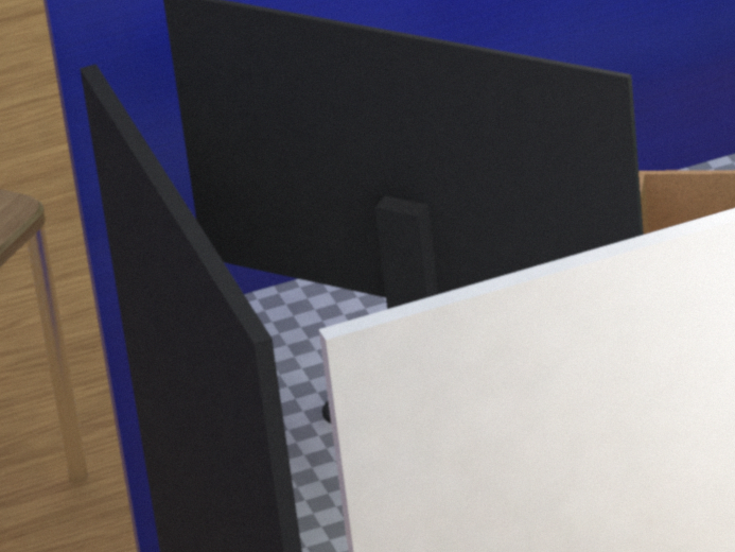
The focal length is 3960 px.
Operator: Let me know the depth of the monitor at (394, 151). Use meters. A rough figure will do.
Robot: 4.4 metres
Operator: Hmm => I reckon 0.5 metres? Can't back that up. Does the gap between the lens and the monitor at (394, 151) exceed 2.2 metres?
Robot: Yes
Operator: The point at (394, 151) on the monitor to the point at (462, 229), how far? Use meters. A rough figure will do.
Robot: 0.1 metres
